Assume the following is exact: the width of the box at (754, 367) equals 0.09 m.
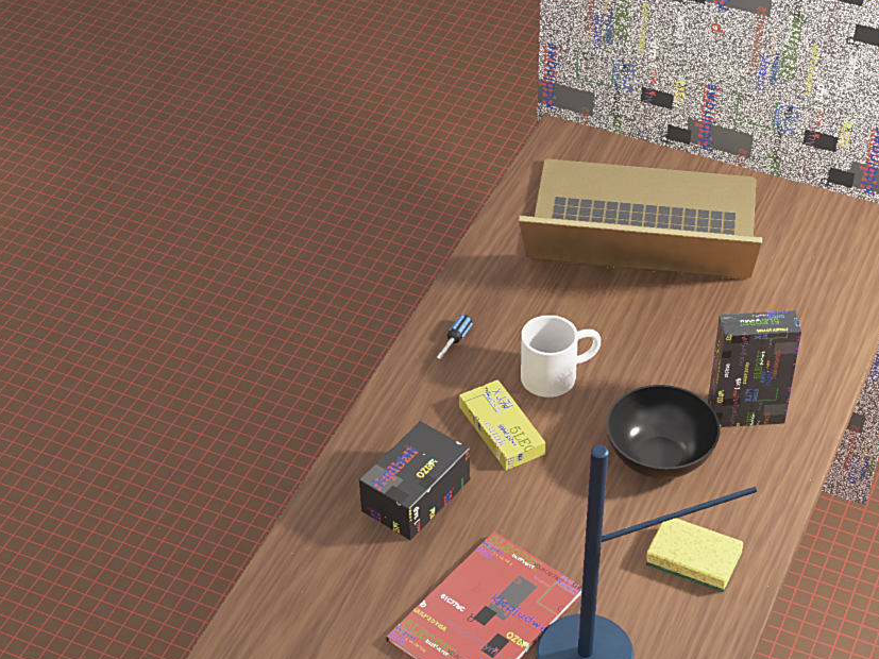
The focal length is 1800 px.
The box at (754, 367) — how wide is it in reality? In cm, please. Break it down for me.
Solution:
True span = 9.0 cm (your figure)
There's nothing to calculate: the width is 9.0 cm.
